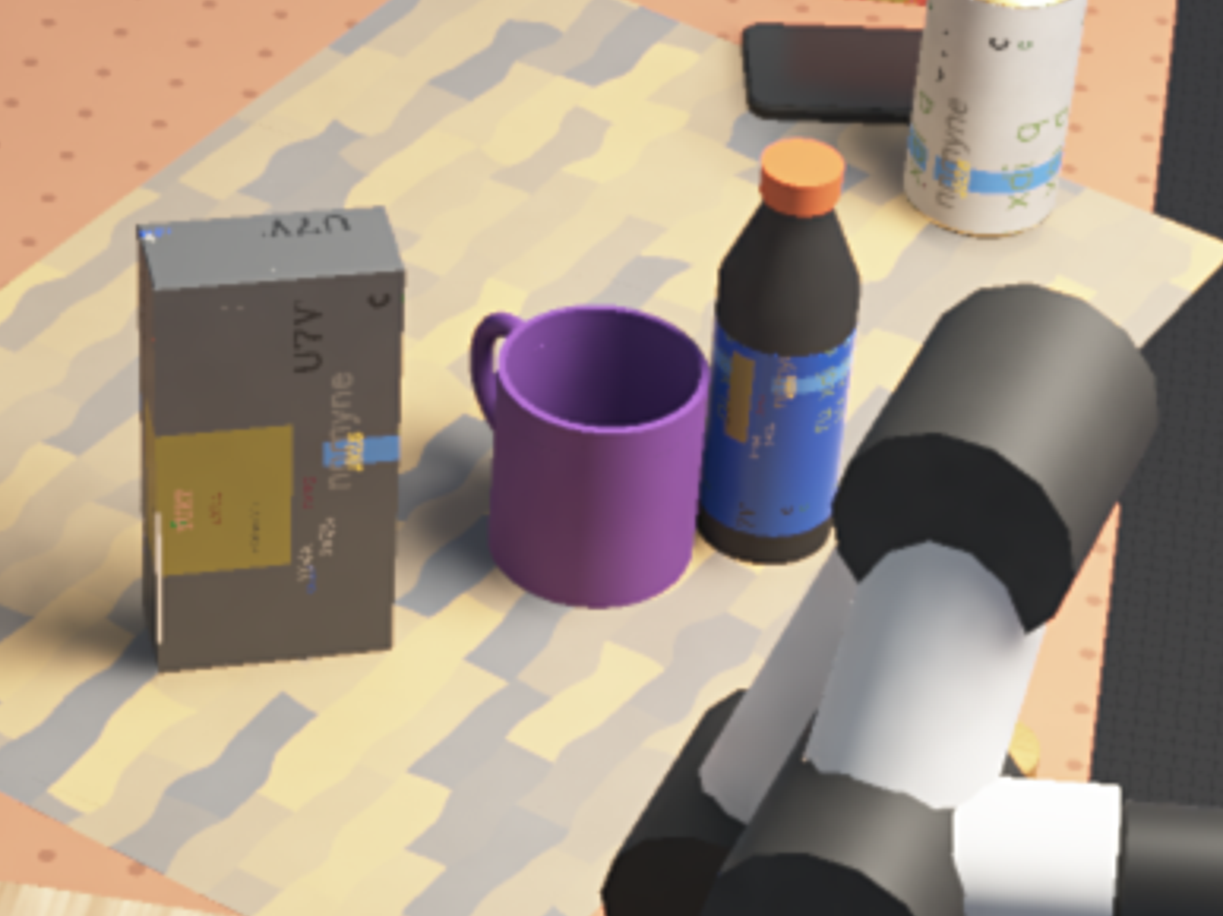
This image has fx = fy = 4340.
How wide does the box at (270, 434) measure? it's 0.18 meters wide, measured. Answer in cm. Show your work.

Real size ≈ 18.0 cm (given)
So the width is 18.0 cm.
